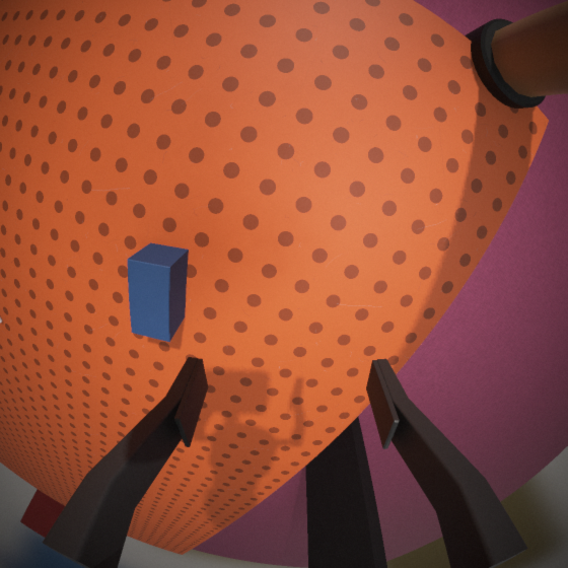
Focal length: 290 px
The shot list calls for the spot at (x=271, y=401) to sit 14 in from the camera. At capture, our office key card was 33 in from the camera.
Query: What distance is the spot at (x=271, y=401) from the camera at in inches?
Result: roughly 12.5 in
